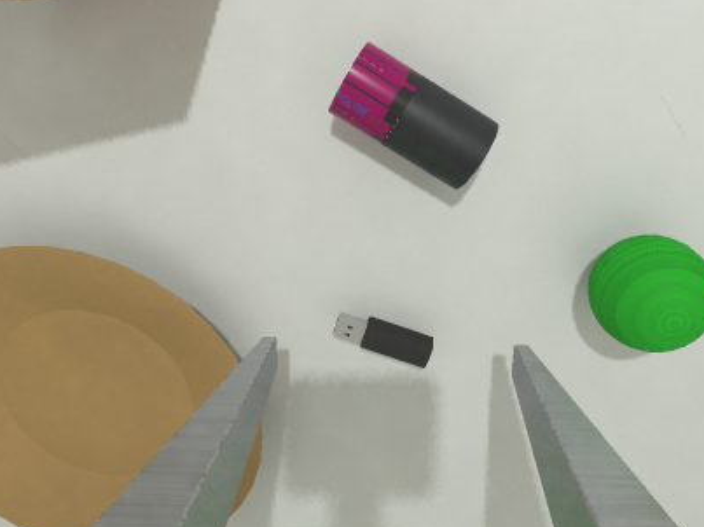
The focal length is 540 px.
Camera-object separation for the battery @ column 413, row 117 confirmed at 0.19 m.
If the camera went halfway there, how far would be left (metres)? 0.095 m
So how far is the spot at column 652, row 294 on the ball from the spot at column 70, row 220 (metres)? 0.255 m
